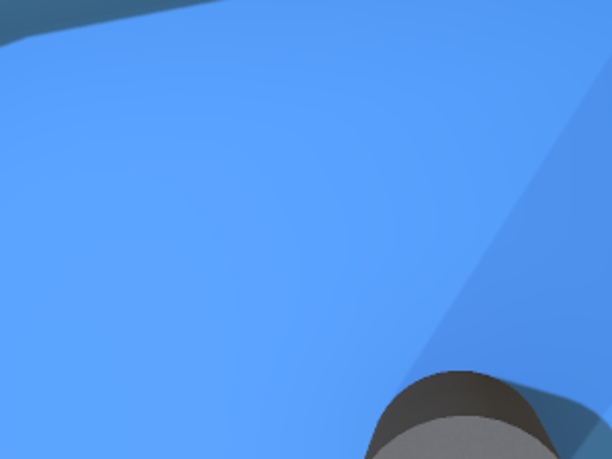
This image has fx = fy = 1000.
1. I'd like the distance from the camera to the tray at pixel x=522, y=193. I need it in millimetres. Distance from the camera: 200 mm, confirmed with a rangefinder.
200 mm
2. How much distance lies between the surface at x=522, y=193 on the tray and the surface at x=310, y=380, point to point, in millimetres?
58 mm
